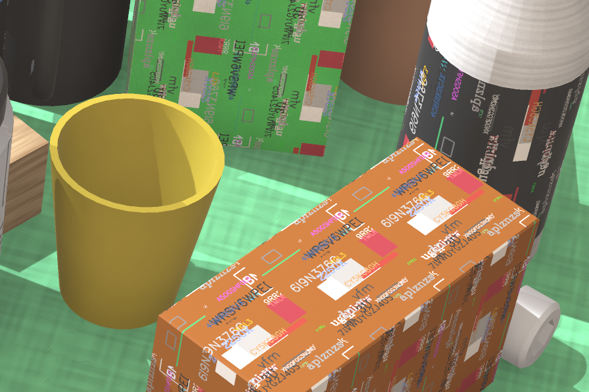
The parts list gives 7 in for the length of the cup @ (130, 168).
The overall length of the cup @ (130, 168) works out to 7 in.
